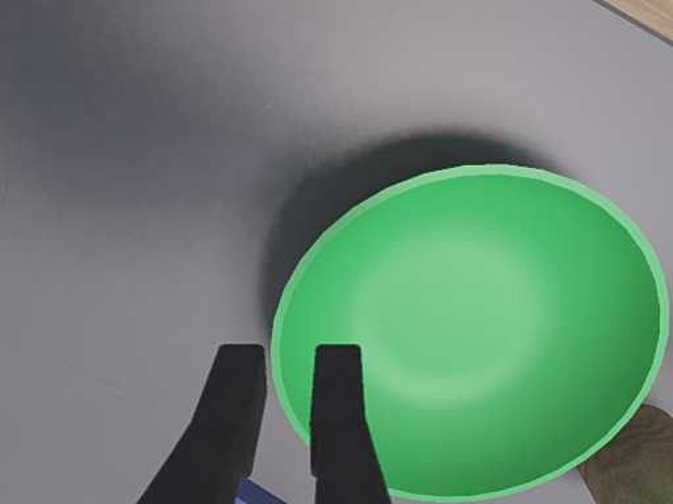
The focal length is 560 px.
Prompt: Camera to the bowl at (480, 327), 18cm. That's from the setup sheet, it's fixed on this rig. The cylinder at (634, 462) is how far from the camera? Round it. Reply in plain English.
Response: 18cm.

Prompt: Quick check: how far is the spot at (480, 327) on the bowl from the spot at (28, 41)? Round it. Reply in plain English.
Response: I get 15cm.

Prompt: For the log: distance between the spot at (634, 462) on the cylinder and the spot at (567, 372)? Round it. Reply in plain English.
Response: 4cm

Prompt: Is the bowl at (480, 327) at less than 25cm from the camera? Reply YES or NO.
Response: YES.

